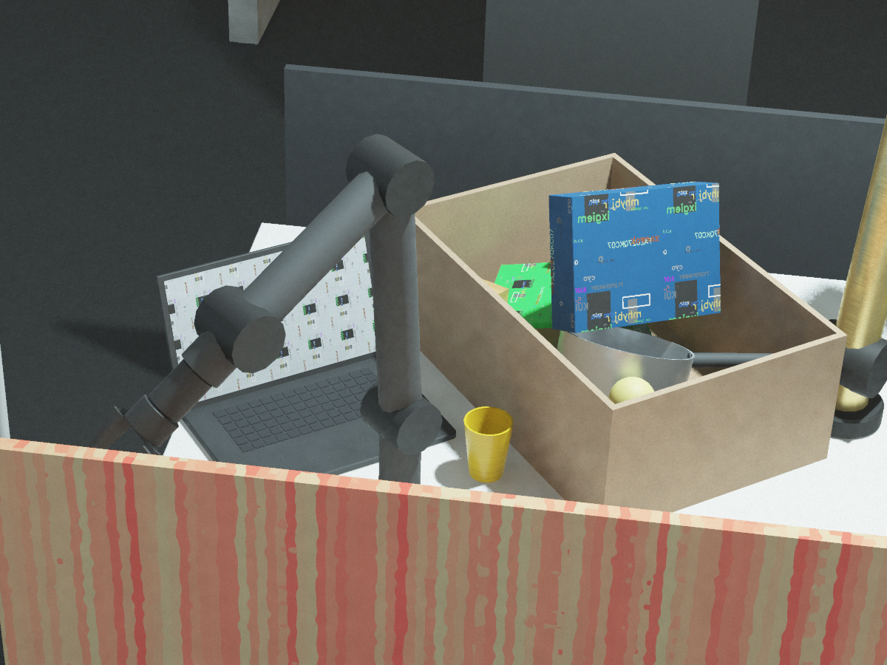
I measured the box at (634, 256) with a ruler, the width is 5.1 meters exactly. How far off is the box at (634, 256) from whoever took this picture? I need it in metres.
3.04 meters from the camera.
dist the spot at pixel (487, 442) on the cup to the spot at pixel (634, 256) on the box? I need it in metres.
~0.35 meters
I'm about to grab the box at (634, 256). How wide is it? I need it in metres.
I think there's been a mix-up: it looks like 0.2 meters, not 5.1 meters.
